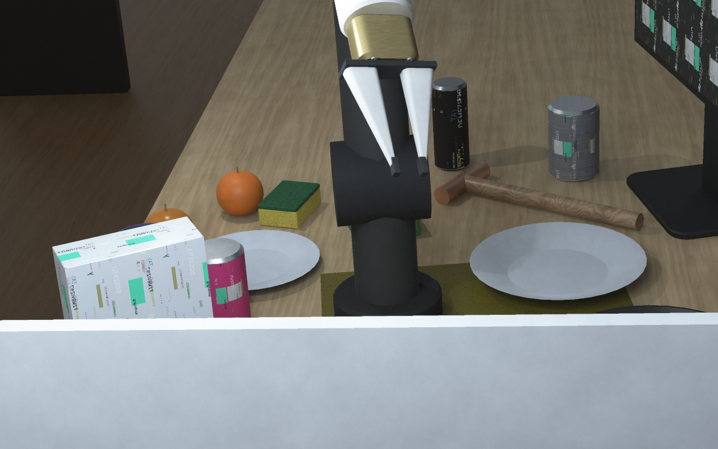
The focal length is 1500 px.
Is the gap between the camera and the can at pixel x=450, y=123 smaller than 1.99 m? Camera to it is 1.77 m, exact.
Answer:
yes
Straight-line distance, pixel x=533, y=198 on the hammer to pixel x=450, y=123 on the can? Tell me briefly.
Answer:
0.16 m
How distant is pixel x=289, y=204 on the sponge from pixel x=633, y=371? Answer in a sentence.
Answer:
It comes to 0.74 m.
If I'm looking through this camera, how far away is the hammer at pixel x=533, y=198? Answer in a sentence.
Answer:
The camera is 1.67 m from the hammer at pixel x=533, y=198.
